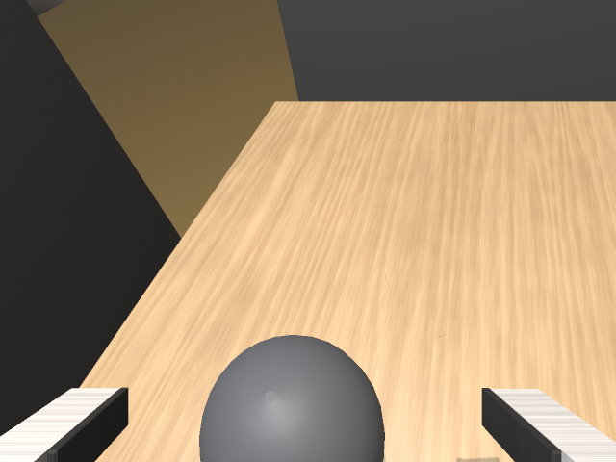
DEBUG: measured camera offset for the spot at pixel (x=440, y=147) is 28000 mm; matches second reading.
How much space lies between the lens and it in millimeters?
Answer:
About 284 mm, going by the photo. Is 28000 mm a typo?
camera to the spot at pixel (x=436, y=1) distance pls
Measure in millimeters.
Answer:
340 mm.
